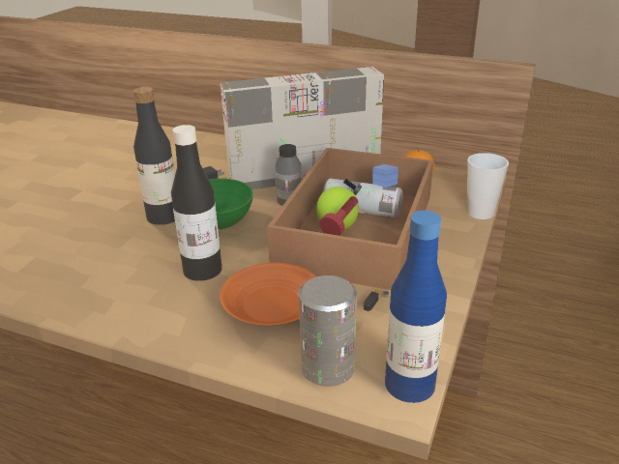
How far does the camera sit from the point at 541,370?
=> Roughly 179.8 centimetres
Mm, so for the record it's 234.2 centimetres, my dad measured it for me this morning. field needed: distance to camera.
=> 234.2 centimetres
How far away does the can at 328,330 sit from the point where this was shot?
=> Roughly 88.5 centimetres
